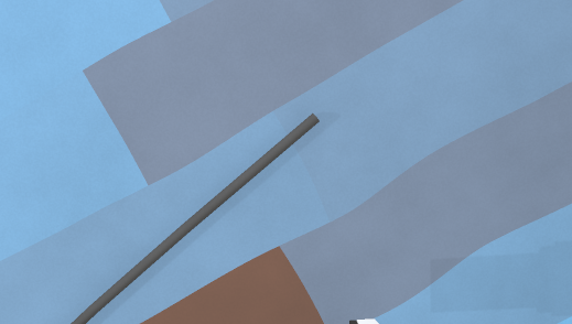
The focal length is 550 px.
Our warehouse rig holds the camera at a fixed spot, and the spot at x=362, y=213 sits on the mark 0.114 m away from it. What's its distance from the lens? 0.114 m, going by the figure you gave.
